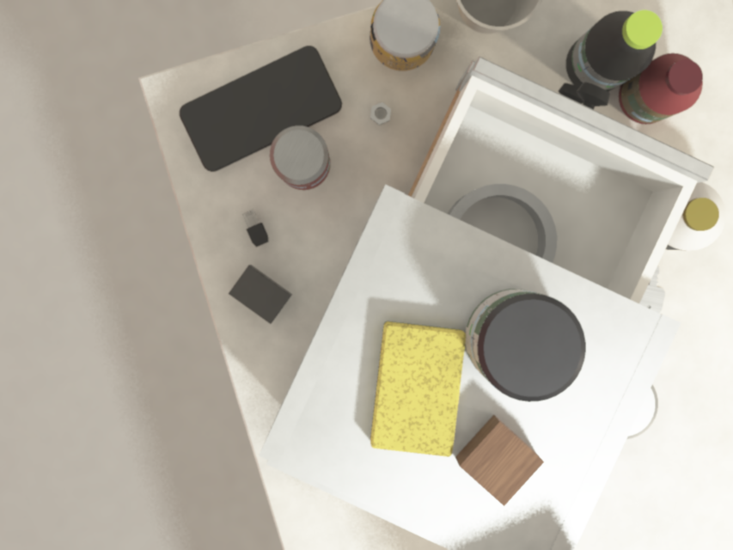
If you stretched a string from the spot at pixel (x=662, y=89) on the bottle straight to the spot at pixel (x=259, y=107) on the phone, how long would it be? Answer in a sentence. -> A straight line from the spot at pixel (x=662, y=89) on the bottle to the spot at pixel (x=259, y=107) on the phone would be 0.39 m long.
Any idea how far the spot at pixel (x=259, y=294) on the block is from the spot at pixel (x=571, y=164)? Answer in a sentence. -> The distance from the spot at pixel (x=259, y=294) on the block to the spot at pixel (x=571, y=164) is 0.337 m.
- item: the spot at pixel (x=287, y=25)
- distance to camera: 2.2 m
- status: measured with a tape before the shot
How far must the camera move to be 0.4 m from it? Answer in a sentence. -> It works out to 1.8 m.
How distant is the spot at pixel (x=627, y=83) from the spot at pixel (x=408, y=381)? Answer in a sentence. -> A straight line from the spot at pixel (x=408, y=381) to the spot at pixel (x=627, y=83) would be 0.459 m long.
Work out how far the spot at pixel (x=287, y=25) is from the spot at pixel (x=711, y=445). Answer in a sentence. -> Measured in 3D, the distance from the spot at pixel (x=287, y=25) to the spot at pixel (x=711, y=445) is 1.103 m.
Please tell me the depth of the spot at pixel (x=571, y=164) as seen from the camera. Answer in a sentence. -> Seen from the camera, the spot at pixel (x=571, y=164) lies at a depth of 1.186 m.
